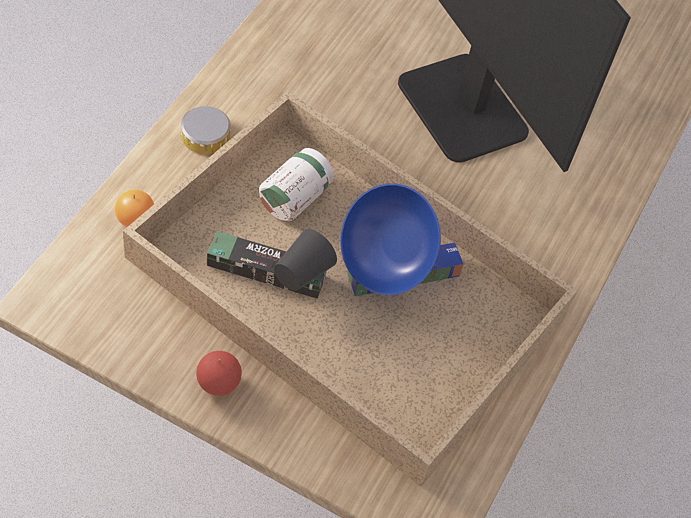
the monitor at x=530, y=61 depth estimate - 199 cm
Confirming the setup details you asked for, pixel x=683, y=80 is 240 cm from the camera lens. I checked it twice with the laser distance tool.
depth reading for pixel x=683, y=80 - 240 cm
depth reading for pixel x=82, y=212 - 208 cm
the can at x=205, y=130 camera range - 216 cm
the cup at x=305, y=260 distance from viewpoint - 195 cm
